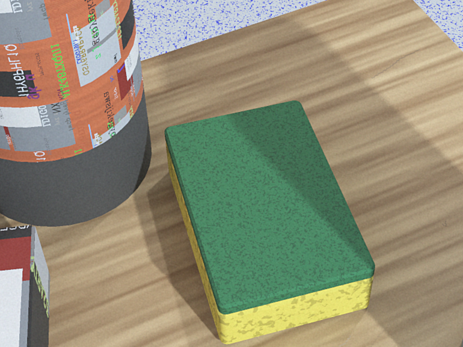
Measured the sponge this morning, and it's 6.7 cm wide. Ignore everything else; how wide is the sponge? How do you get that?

Real size = 6.7 cm (given)
There's nothing to calculate: the width is 6.7 cm.
